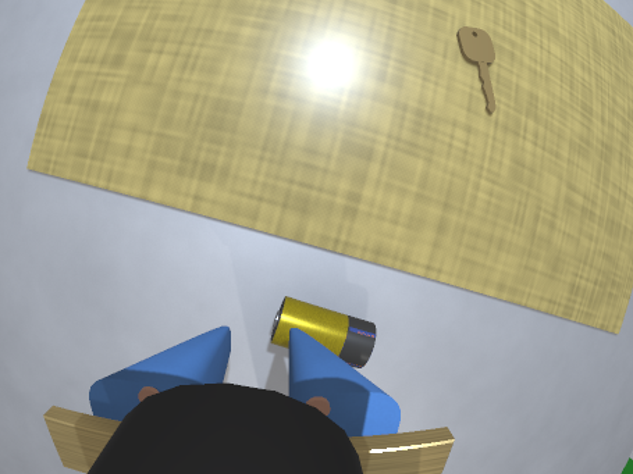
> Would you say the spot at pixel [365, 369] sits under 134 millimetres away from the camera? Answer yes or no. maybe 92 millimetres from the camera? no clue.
No.
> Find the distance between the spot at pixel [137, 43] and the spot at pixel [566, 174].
293 millimetres.
